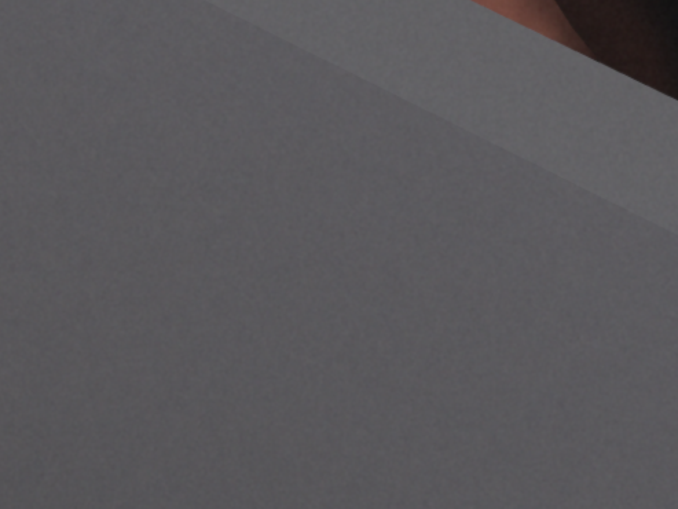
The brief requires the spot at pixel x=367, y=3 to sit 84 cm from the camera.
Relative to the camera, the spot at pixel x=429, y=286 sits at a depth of 36 cm.
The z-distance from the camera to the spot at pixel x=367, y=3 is 34 cm.
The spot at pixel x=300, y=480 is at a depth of 39 cm.
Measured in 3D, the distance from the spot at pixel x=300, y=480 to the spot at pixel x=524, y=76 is 7 cm.
